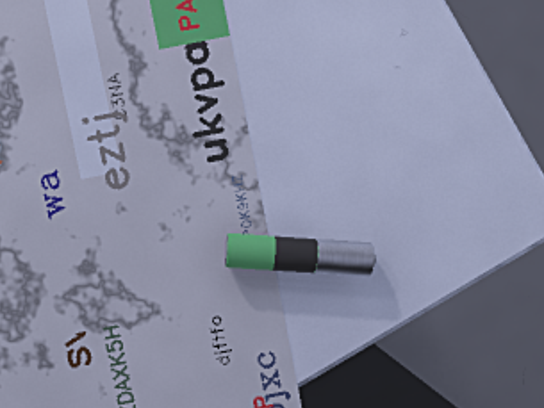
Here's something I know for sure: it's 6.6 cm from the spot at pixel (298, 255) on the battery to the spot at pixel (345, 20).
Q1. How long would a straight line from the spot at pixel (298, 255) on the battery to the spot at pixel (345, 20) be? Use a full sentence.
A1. A string stretched from the spot at pixel (298, 255) on the battery to the spot at pixel (345, 20) would measure 6.6 cm.

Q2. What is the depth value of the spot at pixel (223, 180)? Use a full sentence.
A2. In camera coordinates, the spot at pixel (223, 180) has a depth of 16.4 cm.

